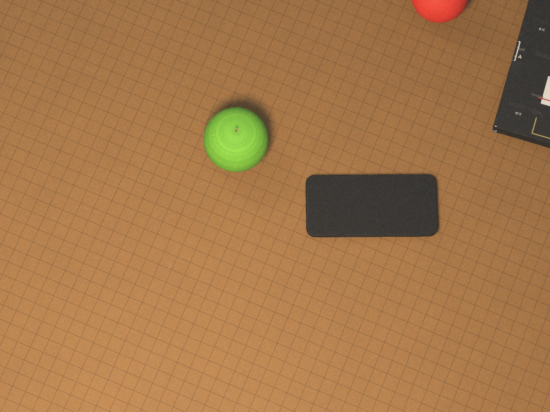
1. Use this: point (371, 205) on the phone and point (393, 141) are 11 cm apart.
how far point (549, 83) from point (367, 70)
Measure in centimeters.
28
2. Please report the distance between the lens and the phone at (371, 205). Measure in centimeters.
249
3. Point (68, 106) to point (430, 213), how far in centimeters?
58
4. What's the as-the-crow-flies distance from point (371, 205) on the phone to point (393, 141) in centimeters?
11
